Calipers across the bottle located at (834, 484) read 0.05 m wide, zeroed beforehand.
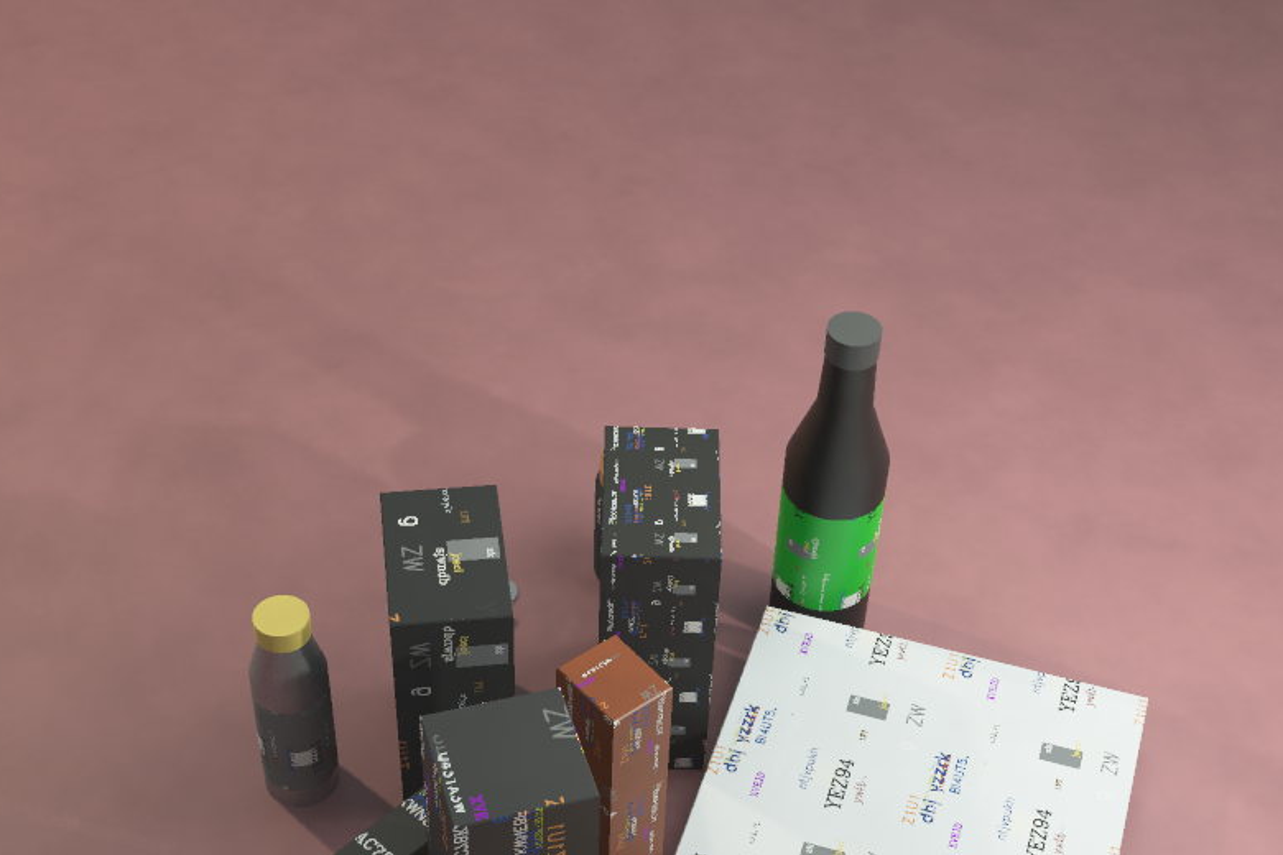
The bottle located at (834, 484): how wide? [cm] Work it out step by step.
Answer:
Real size ≈ 5.0 cm (given)
So the width is 5.0 cm.
